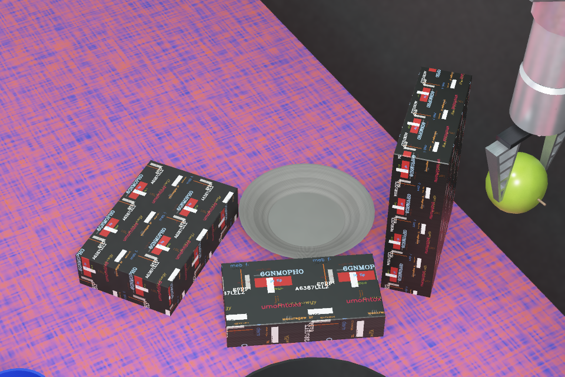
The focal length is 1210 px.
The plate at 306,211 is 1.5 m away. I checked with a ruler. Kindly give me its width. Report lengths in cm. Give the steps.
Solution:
Distance = 150.0 cm (from the question)
Edges: (238, 214), (374, 206)
Apparent size = √((374 − 238)² + (214 − 206)²) = 136 px
Physical size = distance × apparent size / focal length = 150.0 × 136 / 1210 = 16.9 cm
